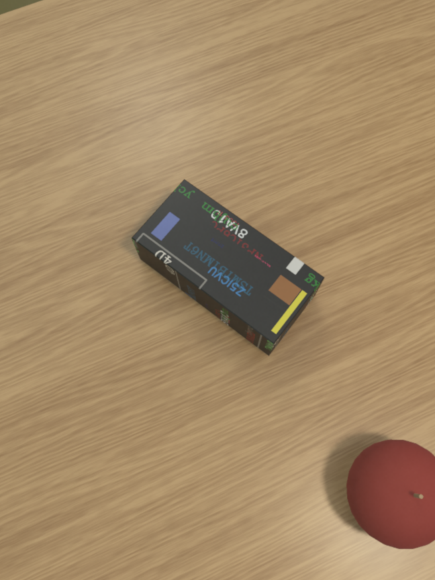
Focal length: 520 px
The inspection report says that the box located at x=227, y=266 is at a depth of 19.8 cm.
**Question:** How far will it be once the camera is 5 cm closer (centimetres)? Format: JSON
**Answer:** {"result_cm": 14.8}

